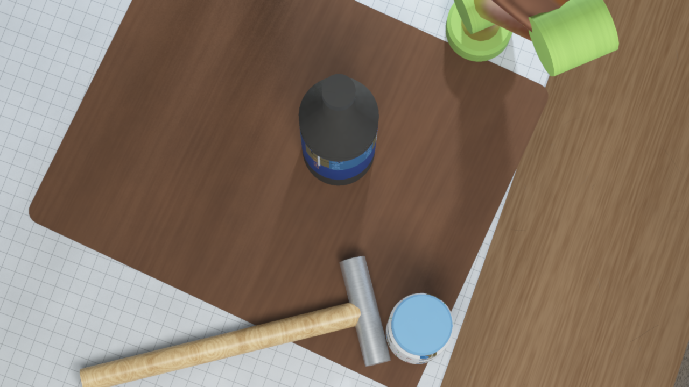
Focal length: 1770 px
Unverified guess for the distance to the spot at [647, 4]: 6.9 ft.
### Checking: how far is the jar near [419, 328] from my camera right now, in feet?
5.6 ft.

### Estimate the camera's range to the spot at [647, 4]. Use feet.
8.2 ft.

